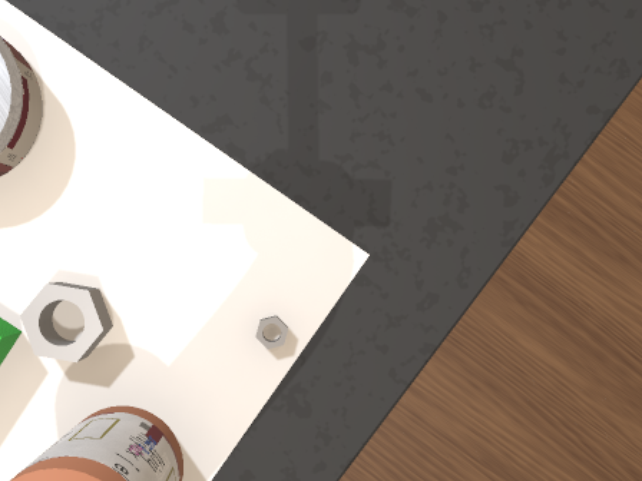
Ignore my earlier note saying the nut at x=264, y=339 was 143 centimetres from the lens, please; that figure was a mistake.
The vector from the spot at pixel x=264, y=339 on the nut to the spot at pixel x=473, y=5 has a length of 21.7 centimetres.
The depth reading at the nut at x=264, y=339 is 34.2 centimetres.
